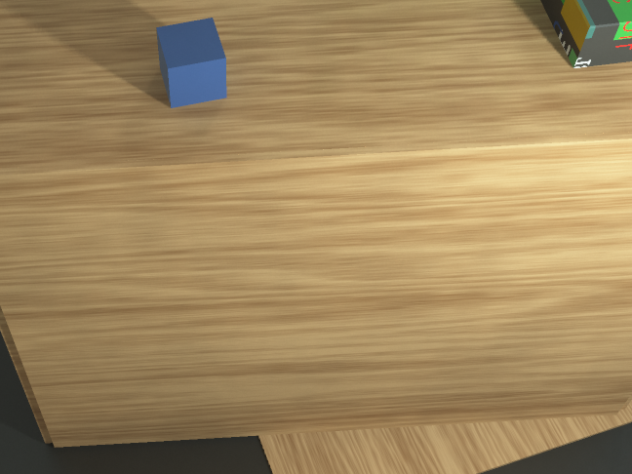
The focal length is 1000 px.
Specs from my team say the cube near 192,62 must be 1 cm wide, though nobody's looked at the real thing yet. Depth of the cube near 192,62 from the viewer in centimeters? 46 cm.
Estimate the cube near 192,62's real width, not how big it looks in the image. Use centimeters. 3.1 cm.
